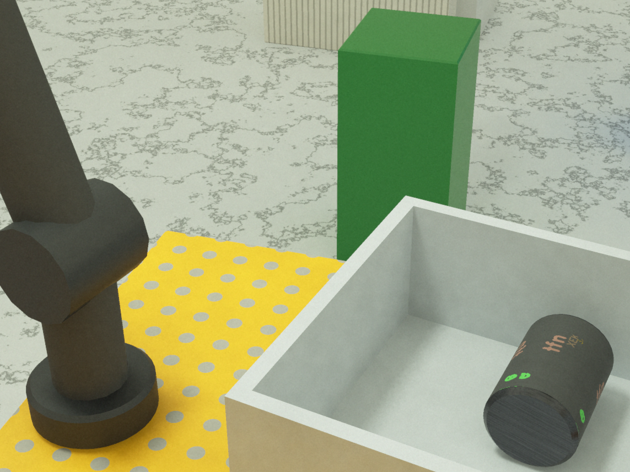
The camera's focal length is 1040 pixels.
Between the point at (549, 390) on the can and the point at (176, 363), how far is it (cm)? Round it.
33 centimeters.

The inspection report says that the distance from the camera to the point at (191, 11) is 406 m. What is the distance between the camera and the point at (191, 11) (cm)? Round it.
It looks closer to 406 centimeters, so I'd double-check that 406 m.

